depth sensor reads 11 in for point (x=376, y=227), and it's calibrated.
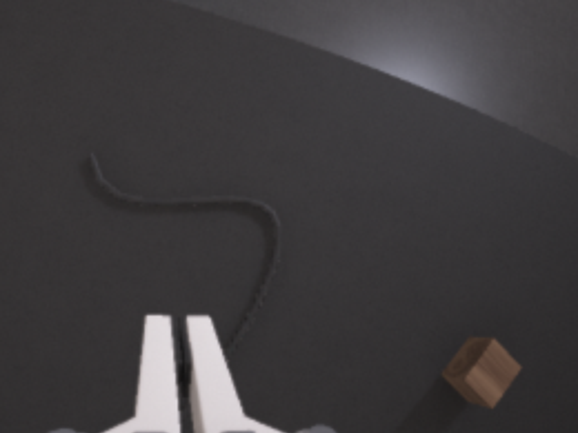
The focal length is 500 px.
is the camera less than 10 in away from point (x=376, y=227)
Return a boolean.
false
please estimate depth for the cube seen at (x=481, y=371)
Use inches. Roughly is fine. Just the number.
10
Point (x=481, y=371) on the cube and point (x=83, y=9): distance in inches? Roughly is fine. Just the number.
12
